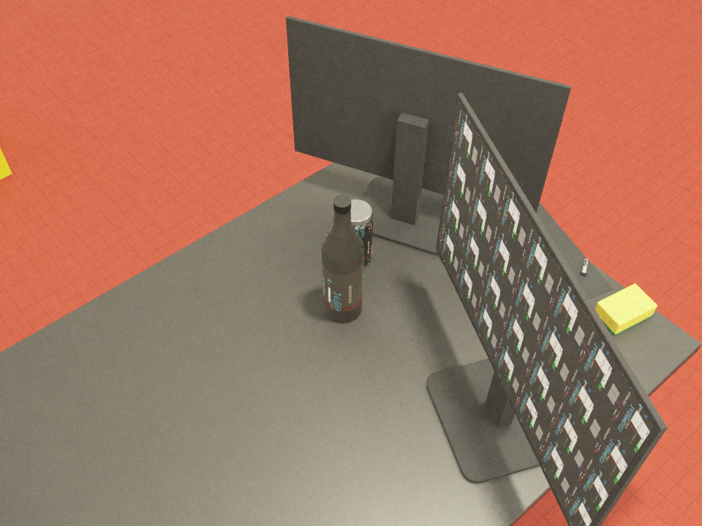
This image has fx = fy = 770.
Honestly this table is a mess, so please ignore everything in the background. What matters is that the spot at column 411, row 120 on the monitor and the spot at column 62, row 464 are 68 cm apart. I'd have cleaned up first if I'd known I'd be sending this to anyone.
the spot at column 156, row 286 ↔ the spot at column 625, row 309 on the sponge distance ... 72 cm.
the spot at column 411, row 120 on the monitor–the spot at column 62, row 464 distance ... 68 cm.
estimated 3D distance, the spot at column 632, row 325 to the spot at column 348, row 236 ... 46 cm.
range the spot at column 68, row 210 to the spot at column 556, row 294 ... 167 cm.
